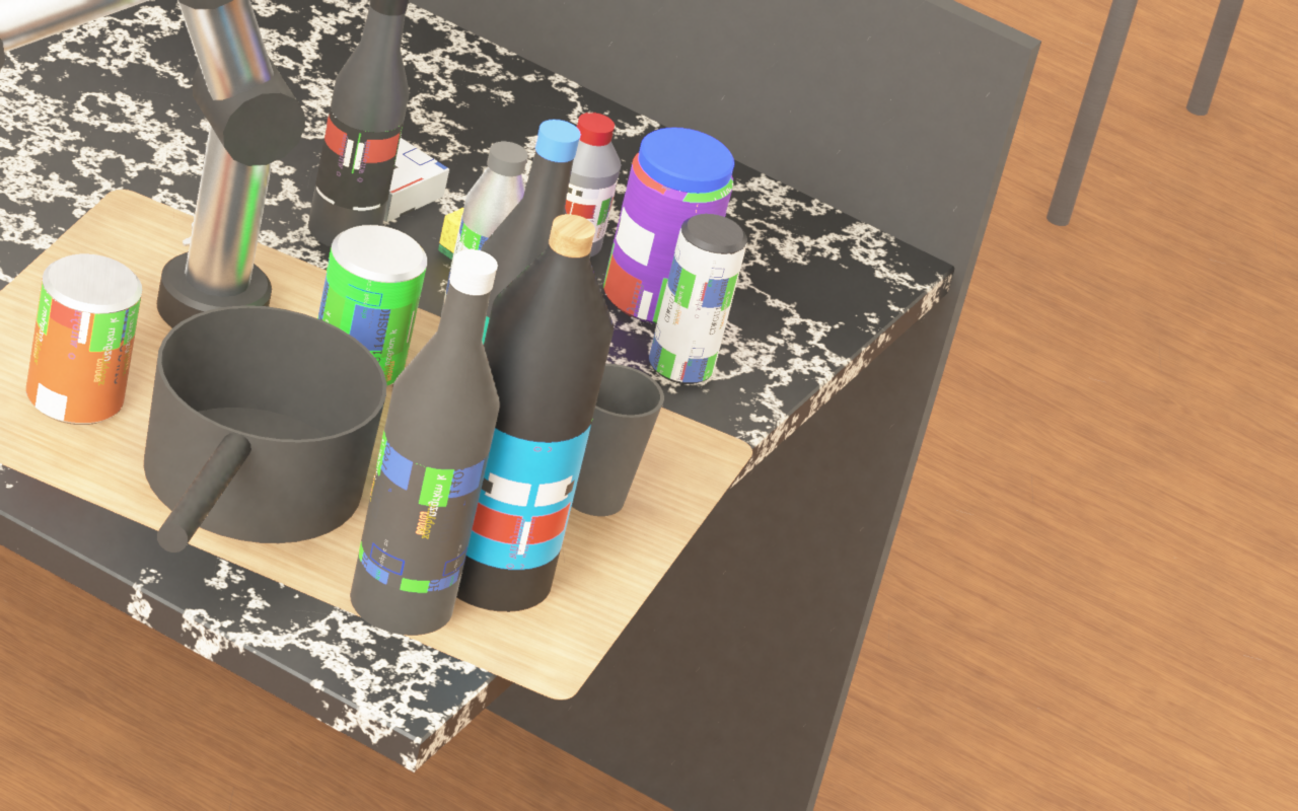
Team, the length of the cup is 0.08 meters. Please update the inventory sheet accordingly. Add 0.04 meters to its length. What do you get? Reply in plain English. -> That would be 0.12 meters.
